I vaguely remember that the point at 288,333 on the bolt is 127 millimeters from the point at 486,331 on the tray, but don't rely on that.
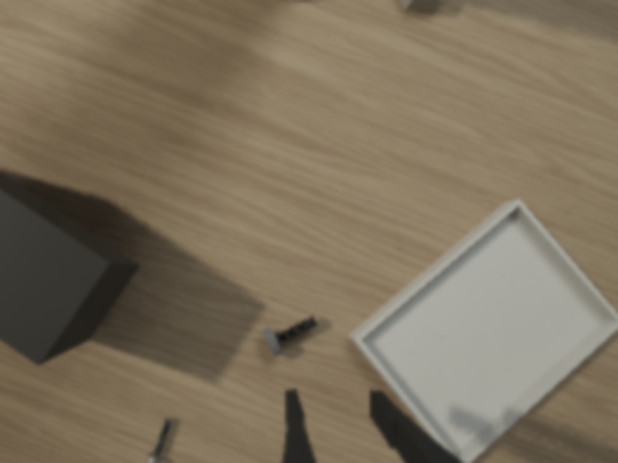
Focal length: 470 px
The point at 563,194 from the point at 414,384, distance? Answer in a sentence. As the crow flies, the point at 563,194 to the point at 414,384 is 131 millimeters.
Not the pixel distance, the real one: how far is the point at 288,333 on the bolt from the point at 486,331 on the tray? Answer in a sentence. From the point at 288,333 on the bolt to the point at 486,331 on the tray it is 103 millimeters.
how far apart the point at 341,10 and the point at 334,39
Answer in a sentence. Measured point to point, the point at 341,10 and the point at 334,39 are 17 millimeters apart.
